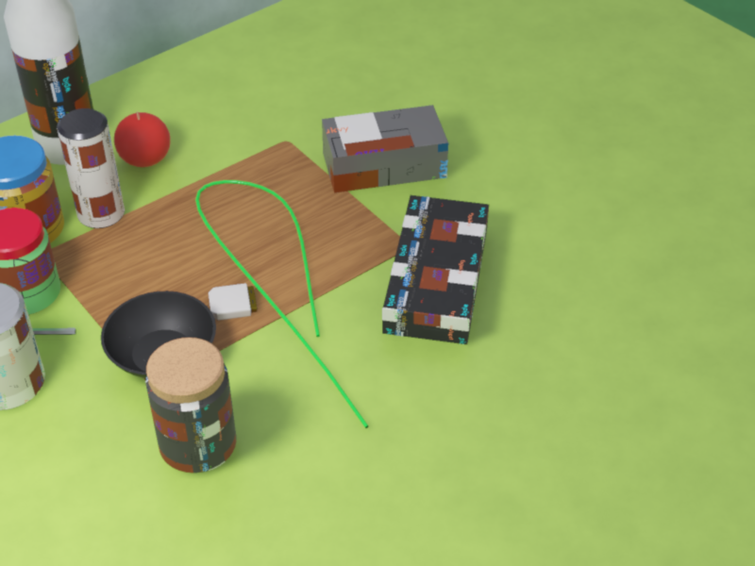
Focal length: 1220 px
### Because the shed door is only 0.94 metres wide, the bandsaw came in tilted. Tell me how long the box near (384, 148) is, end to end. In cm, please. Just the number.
14.3

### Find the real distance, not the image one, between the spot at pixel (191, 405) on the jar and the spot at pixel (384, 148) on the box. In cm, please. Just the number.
45

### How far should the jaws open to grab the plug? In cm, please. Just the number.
4.6

